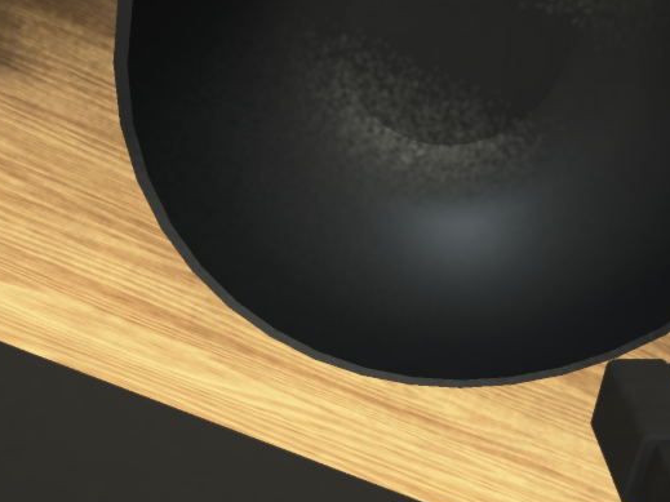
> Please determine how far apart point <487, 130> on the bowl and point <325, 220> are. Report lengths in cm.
5.5 centimeters
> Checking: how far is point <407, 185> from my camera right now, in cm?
22.6 centimeters
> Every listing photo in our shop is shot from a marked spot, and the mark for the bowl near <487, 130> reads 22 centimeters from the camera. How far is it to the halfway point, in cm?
11 centimeters
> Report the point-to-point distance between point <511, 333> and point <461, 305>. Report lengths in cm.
1.7 centimeters
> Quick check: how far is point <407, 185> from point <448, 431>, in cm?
12 centimeters
